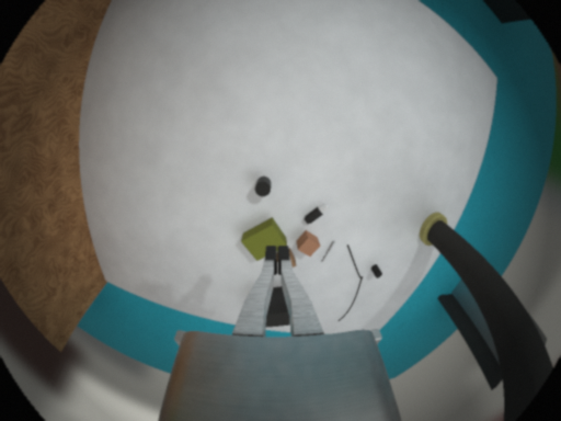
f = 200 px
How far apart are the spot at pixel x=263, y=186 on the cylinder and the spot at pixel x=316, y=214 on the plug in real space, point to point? 11.4 centimetres
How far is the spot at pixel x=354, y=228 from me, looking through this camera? 39.1 centimetres
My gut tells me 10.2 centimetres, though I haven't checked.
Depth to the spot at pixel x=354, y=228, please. 39.1 centimetres
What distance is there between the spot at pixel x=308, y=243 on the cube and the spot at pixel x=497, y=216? 257.7 centimetres
